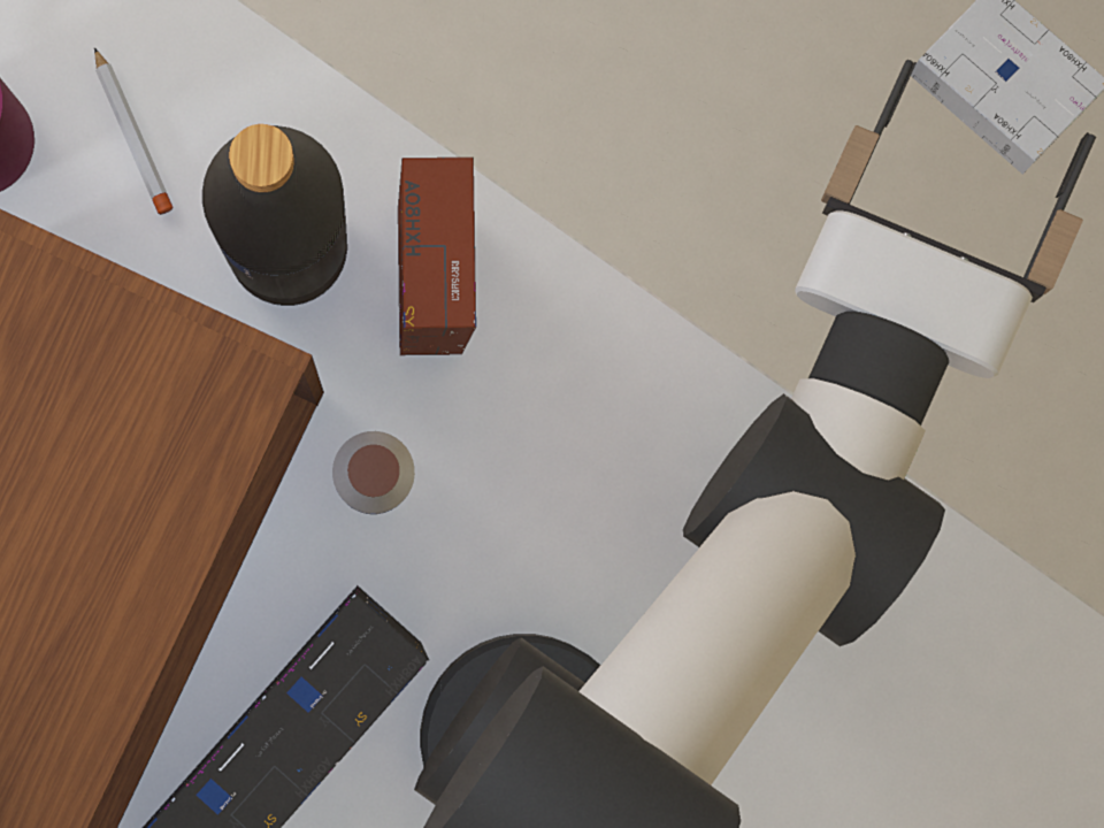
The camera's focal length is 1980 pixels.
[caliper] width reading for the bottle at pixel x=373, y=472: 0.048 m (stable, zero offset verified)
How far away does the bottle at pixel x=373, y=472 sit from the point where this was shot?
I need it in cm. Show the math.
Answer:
Actual size ~ 4.8 cm (from the question)
Endpoints: (332, 472), (414, 472)
Apparent size = 414 - 332 = 82 px
Distance = focal length * actual size / apparent size = 1980 * 4.8 / 82 = 115.9 cm
